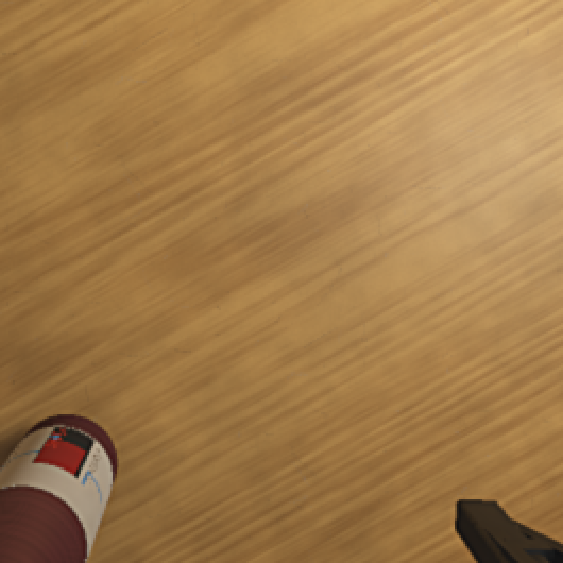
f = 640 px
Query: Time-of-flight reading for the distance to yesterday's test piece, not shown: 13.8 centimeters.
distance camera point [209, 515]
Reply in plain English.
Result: Close to 30.9 centimeters.
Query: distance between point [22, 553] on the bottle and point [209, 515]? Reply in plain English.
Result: About 11.9 centimeters apart.
